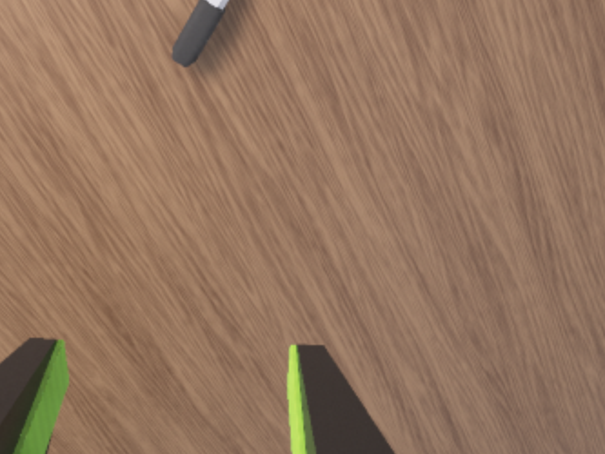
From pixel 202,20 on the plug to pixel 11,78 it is 124 mm.
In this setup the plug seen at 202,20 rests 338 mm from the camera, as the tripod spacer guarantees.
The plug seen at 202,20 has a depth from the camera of 338 mm.
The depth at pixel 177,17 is 350 mm.
